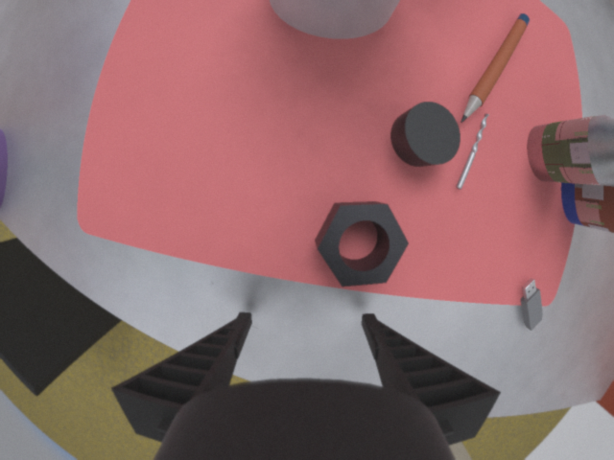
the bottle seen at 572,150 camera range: 9 centimeters
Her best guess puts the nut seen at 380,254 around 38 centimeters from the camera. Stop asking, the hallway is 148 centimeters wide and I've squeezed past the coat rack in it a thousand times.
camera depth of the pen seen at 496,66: 11 centimeters
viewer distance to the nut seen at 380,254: 13 centimeters
